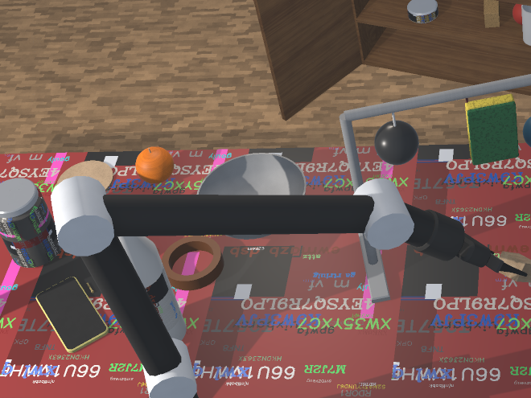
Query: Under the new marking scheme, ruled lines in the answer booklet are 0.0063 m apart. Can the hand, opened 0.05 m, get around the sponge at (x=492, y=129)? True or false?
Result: False
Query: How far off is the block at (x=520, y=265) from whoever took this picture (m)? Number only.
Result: 1.7
